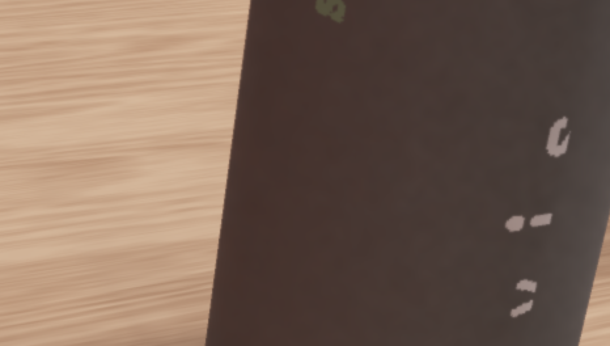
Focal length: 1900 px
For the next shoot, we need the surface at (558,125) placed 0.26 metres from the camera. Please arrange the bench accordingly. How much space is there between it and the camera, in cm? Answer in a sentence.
I'd estimate 29.2cm.

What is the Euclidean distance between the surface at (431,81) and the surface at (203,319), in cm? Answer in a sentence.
It comes to 10.7cm.

